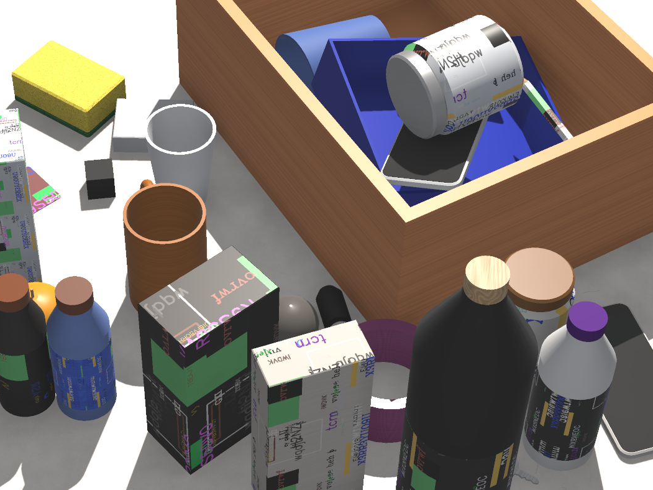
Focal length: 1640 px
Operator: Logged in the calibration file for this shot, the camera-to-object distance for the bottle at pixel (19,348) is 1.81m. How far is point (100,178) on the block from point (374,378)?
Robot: 0.45m
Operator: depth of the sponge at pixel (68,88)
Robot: 2.2m
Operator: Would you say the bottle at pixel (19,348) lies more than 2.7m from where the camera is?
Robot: no
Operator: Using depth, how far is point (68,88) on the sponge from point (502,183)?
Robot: 0.66m
